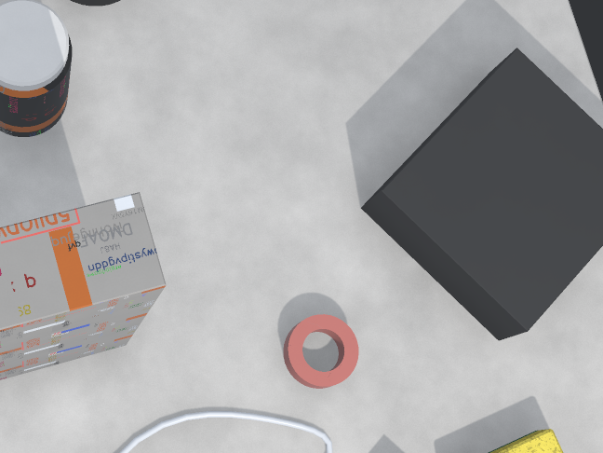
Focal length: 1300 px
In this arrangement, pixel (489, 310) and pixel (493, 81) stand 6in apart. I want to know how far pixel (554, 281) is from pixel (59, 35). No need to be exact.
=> Straight line: 14in.
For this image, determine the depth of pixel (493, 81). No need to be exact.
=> 35in from the camera.
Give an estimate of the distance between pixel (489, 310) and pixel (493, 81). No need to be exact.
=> You said it's 6in.
